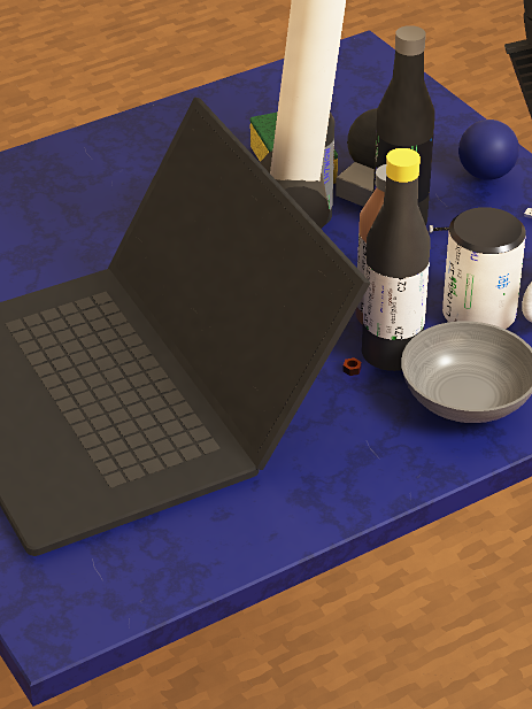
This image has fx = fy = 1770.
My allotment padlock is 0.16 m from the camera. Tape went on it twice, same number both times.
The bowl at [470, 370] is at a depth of 1.7 m.
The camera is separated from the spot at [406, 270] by 1.7 m.
